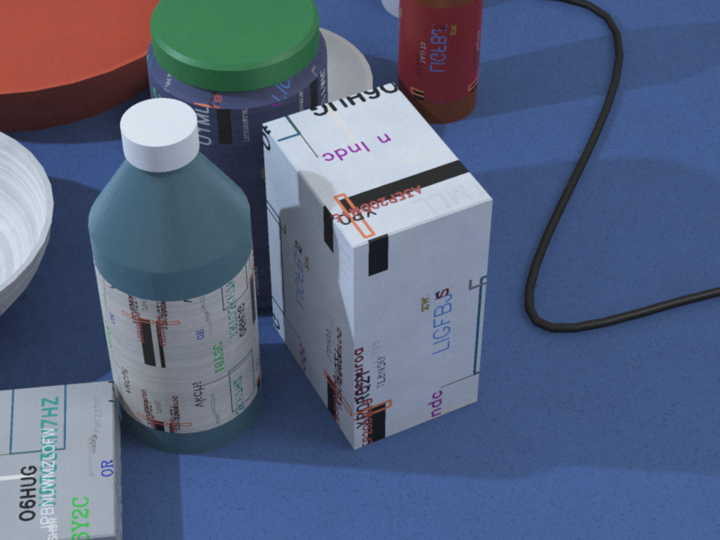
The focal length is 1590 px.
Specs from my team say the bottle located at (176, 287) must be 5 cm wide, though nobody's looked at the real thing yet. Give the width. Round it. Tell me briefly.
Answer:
Roughly 7 cm.
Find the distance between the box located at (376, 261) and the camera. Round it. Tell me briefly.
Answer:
About 64 cm.
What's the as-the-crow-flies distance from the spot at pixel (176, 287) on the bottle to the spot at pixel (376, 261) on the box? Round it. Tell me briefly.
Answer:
Roughly 8 cm in a straight line.
